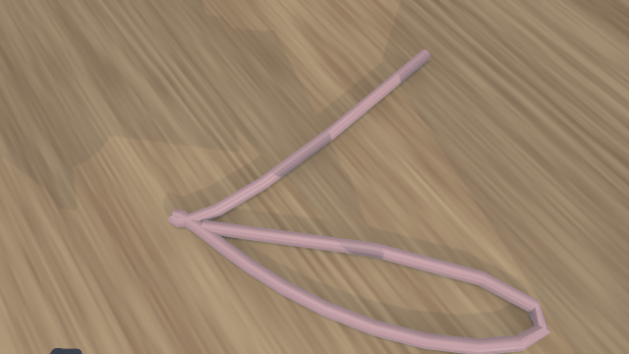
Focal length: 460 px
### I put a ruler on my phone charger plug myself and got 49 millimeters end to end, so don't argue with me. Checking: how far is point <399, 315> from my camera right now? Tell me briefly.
139 millimeters or so.

